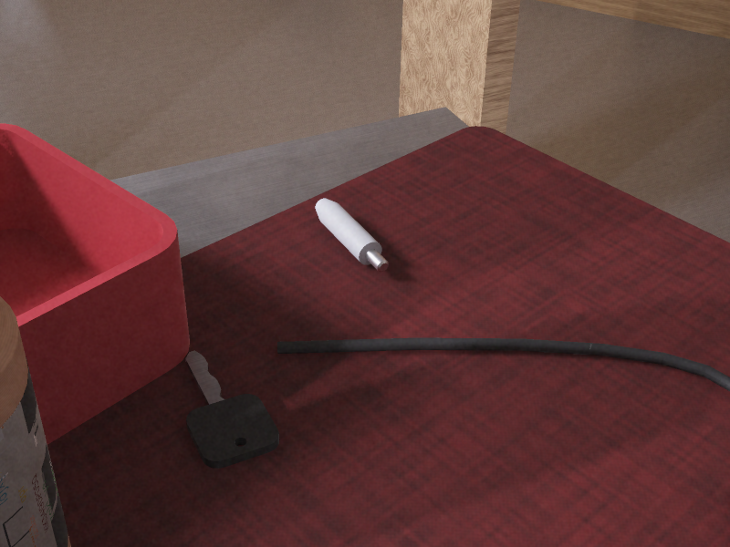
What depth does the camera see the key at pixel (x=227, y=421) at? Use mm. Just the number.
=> 346
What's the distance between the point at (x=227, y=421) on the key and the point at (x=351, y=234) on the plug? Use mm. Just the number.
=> 112
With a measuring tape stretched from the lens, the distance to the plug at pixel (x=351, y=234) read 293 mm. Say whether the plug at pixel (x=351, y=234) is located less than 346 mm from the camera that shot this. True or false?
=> true
